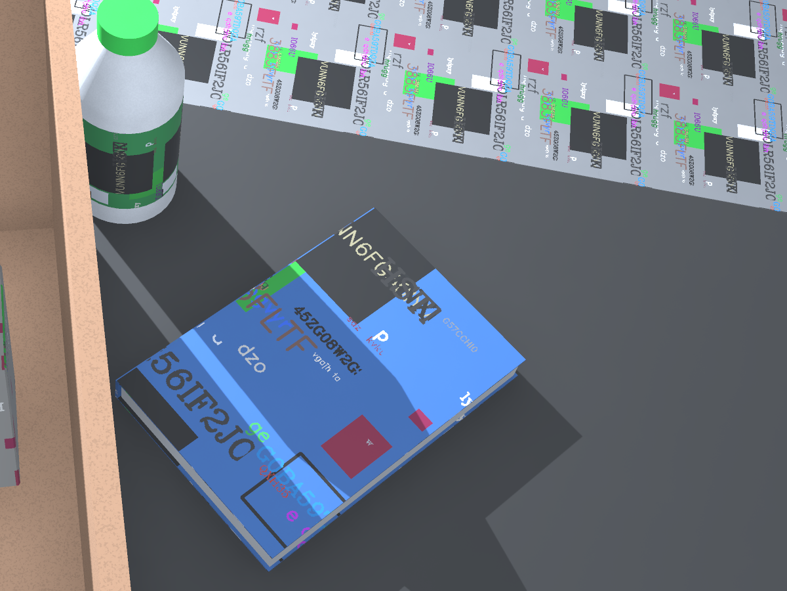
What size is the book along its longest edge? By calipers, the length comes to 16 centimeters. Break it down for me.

True size = 16.0 cm (as stated)
No estimate is needed, so the answer is 16.0 cm.
